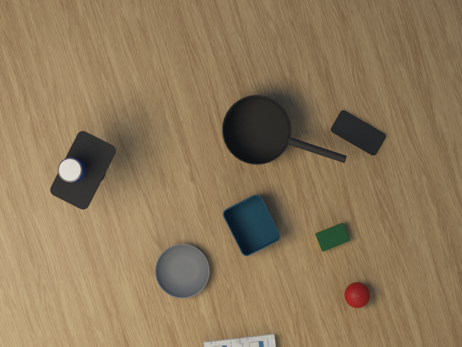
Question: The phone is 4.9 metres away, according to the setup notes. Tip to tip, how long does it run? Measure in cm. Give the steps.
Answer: Distance ≈ 490.0 cm (your figure)
Opposite edges: (335, 119), (380, 145)
Apparent size = √((380 − 335)² + (145 − 119)²) = 52 px
Focal length ≈ 1650 px
Actual size = distance × apparent size ÷ focal length = 490.0 × 52 ÷ 1650 = 15.4 cm
